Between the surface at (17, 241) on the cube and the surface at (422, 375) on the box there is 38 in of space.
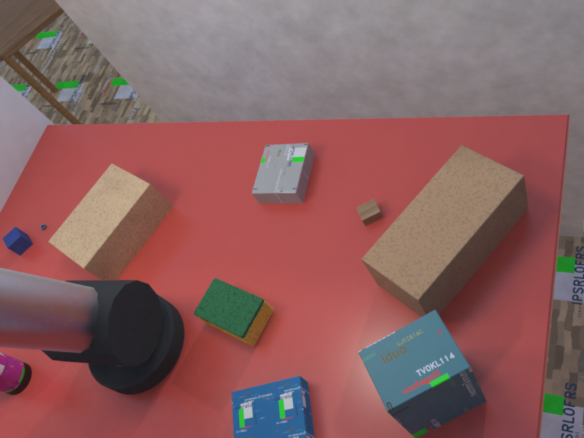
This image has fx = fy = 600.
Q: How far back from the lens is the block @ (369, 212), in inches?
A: 40 in
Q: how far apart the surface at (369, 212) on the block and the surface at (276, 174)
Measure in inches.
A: 8 in
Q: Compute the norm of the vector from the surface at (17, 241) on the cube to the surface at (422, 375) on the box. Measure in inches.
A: 38 in
